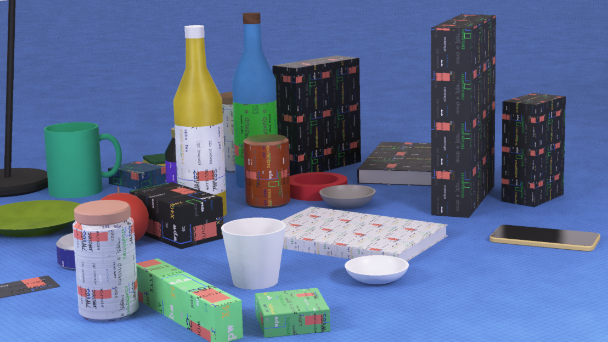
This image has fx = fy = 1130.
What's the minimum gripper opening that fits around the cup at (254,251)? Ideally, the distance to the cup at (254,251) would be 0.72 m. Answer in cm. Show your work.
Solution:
Depth ≈ 145.5 cm
Edge pixels: (226, 253), (281, 253)
Span in the image = 281 − 226 = 55 px
Physical span = depth × span in the image / focal length = 145.5 × 55 / 1130 = 7.1 cm
